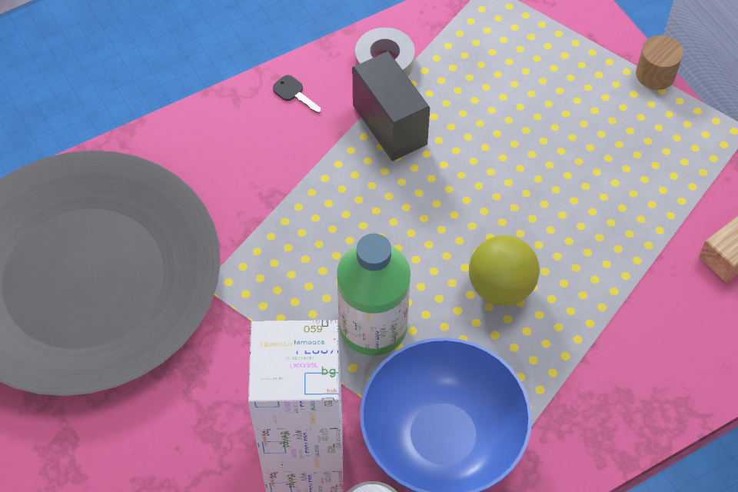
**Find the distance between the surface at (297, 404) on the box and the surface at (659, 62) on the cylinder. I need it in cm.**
59.9 cm

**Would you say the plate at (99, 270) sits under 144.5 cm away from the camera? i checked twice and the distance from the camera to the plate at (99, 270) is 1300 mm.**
yes

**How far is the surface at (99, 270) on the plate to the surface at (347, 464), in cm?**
32.5 cm

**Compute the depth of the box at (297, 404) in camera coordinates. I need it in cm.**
100.6 cm

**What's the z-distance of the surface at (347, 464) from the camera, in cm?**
119.9 cm

